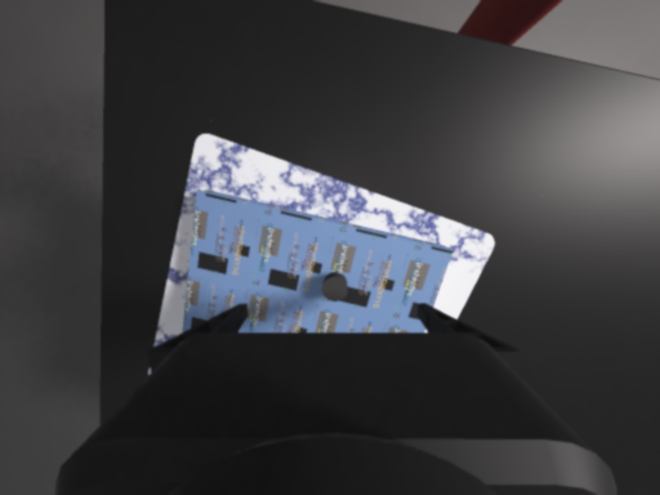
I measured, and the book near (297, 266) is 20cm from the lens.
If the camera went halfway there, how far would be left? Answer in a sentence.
Going by the figure you gave, it's 10cm.
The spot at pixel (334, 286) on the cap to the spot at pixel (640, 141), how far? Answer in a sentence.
Measured point to point, the spot at pixel (334, 286) on the cap and the spot at pixel (640, 141) are 25.7cm apart.
